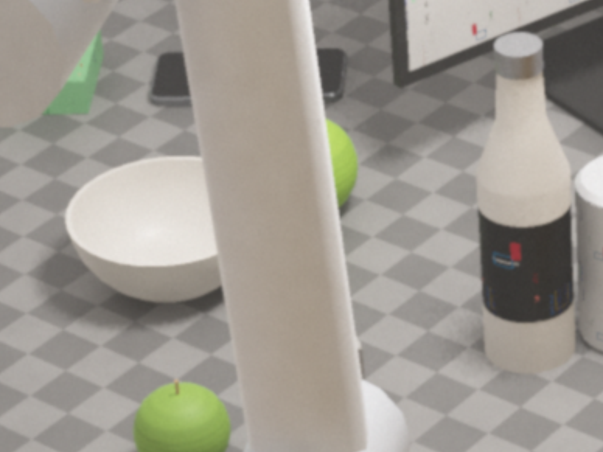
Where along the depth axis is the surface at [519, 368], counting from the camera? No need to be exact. 2.2 metres
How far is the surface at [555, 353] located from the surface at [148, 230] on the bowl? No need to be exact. 0.3 metres
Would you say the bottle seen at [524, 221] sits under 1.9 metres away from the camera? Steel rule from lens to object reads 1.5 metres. Yep
